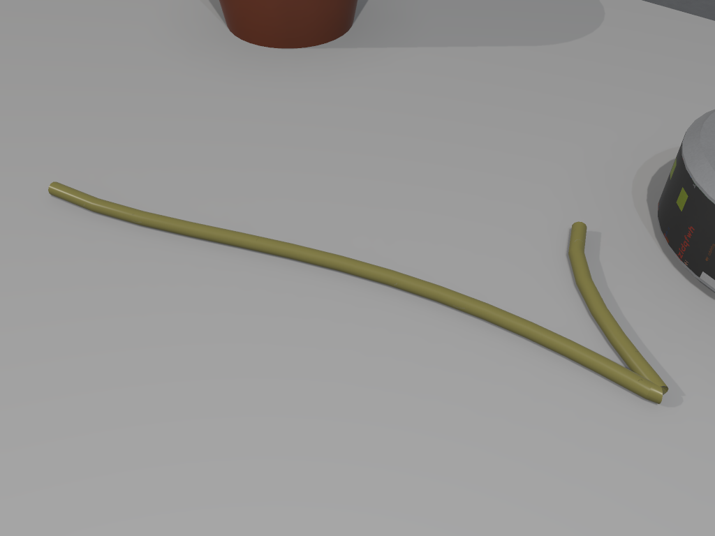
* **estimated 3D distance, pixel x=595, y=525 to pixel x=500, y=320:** 63 millimeters
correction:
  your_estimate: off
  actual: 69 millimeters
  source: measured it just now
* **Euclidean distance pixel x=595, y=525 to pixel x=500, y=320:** 69 millimeters
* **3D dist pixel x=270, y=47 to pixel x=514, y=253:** 187 millimeters
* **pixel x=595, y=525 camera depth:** 184 millimeters
